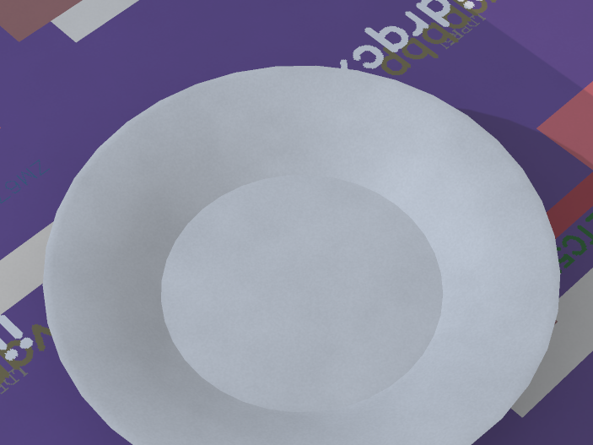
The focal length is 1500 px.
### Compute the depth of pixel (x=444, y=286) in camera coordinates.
46.8 centimeters

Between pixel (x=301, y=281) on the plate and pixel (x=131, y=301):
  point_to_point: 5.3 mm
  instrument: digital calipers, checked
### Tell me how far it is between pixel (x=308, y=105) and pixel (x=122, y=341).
10.5 centimeters

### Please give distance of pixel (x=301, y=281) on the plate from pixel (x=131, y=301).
5.3 mm can't be right. It looks like about 5.3 centimeters.

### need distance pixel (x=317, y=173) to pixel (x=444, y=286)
5.9 centimeters

